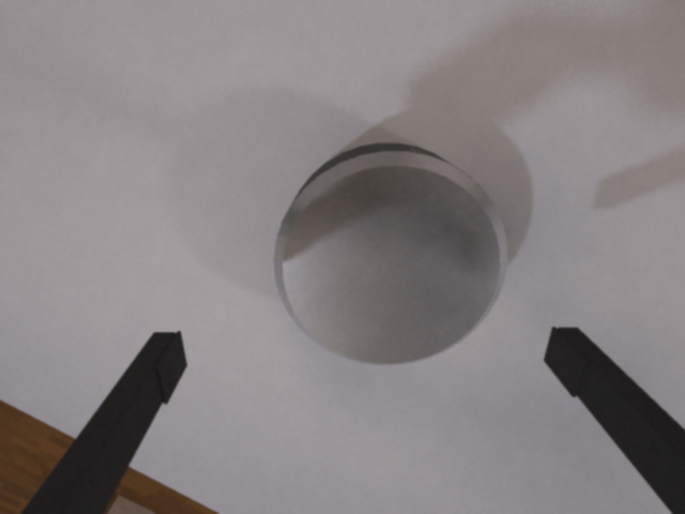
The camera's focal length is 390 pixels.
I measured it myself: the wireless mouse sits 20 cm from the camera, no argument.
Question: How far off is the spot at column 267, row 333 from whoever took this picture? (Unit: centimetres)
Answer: 18.9

